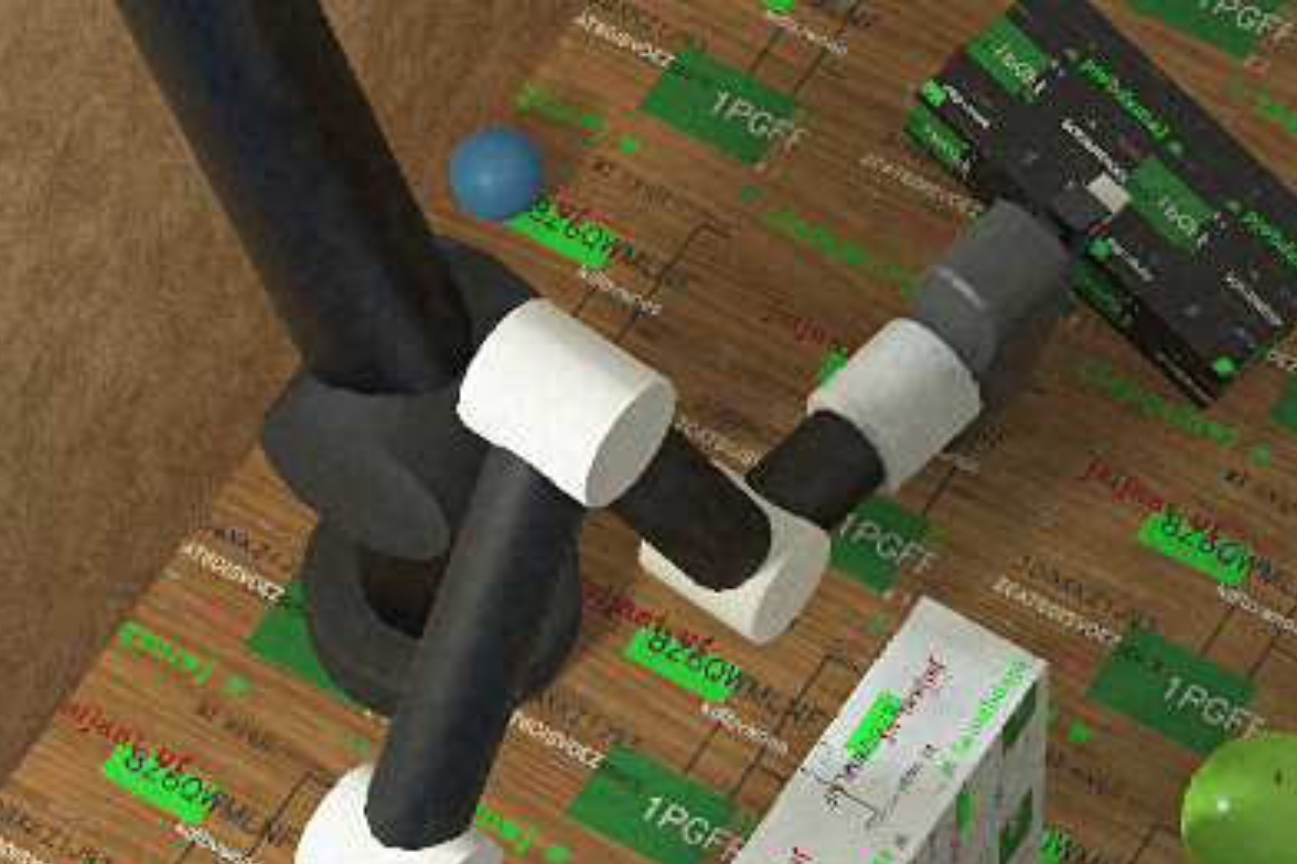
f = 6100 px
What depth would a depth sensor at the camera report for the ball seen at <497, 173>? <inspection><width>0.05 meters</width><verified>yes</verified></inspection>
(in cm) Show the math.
Physical size = 5.0 cm (your figure)
Opposite edges: (451, 173), (544, 173)
Apparent size = 544 - 451 = 93 px
Distance = focal length * physical size / apparent size = 6100 * 5.0 / 93 = 328.0 cm
